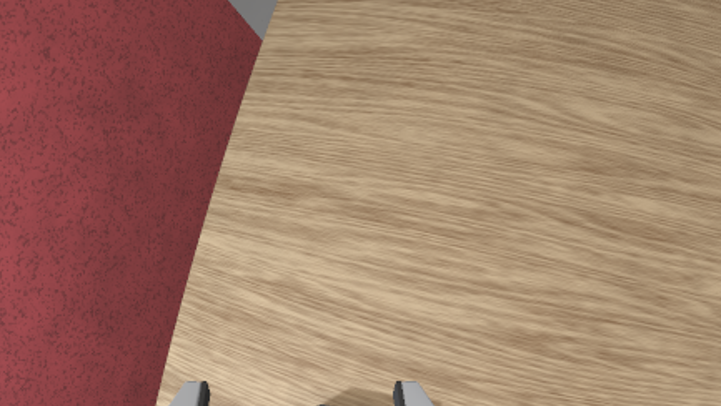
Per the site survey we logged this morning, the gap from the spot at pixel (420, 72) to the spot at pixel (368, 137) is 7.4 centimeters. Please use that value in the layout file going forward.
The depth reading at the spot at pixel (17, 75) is 39.3 centimeters.
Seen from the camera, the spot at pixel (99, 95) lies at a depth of 51.3 centimeters.
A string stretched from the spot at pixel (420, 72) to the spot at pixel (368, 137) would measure 7.4 centimeters.
